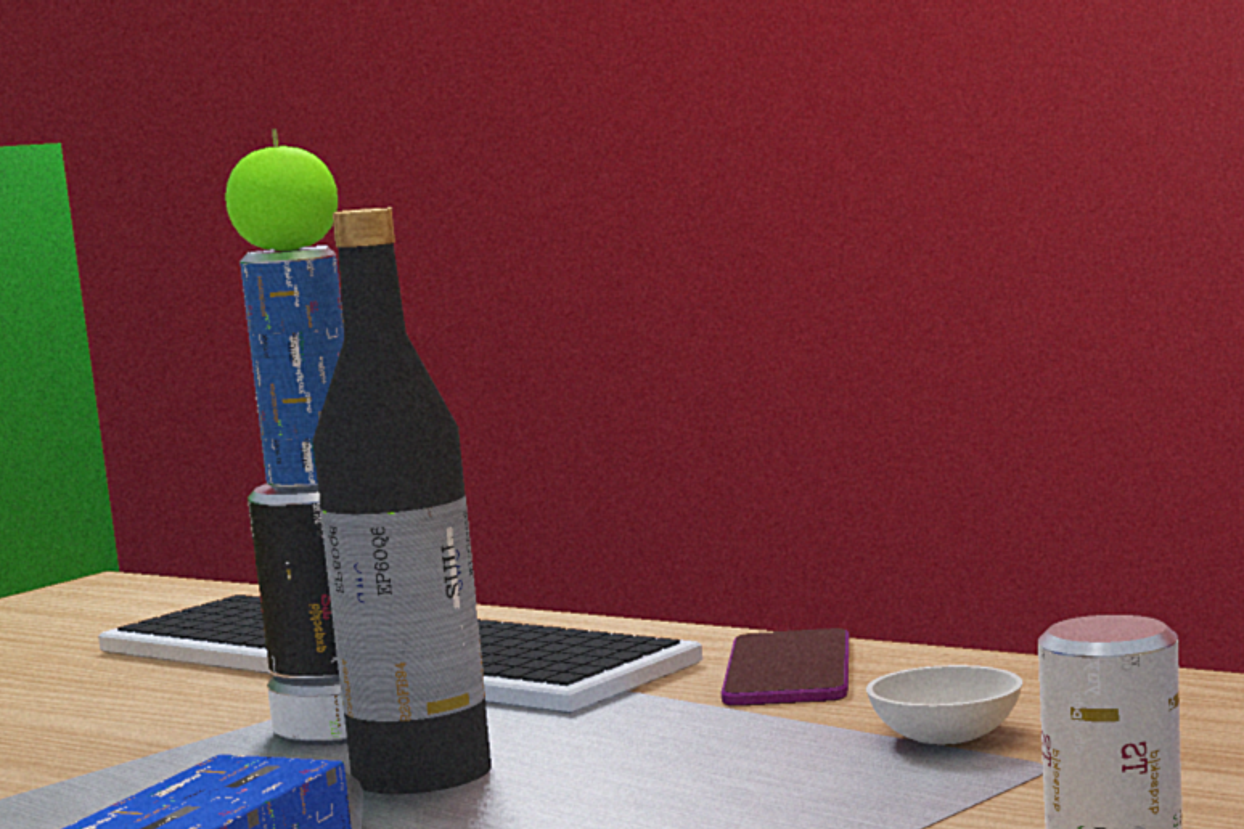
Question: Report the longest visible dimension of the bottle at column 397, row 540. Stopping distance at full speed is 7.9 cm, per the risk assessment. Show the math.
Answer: Depth: about 113.2 cm
Edge pixels: (360, 211), (425, 790)
Span in the image = sqrt((425 - 360)^2 + (790 - 211)^2) = 583 px
Focal length: about 2190 px
True span = depth * span in the image / focal length = 113.2 * 583 / 2190 = 30.1 cm
